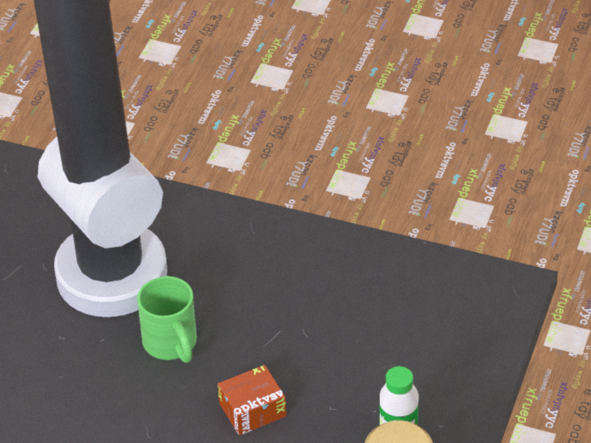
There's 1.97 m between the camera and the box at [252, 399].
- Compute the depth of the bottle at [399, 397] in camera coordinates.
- 1.91 m.
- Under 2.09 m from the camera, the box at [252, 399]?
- yes
